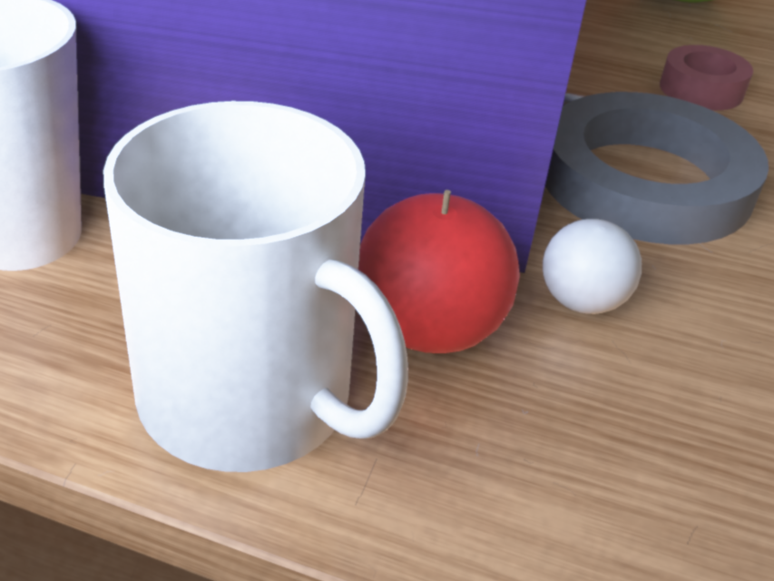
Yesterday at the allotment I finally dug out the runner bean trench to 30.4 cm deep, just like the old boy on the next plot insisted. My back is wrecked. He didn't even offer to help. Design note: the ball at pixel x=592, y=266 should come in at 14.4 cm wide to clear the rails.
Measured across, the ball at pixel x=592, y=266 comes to 4.1 cm.
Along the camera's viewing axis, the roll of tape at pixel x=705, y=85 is 56.5 cm out.
